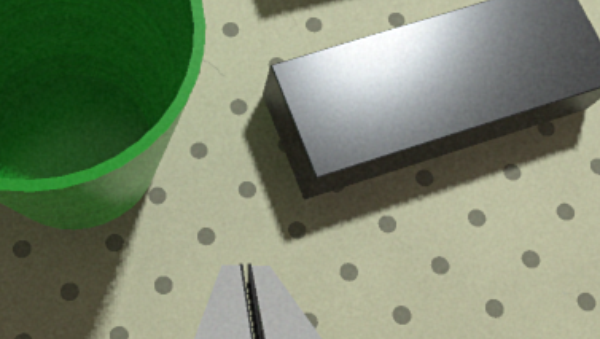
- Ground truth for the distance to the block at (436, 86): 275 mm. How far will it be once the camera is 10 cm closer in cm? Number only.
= 17.5
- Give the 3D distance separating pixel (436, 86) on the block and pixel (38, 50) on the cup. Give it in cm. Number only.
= 13.7
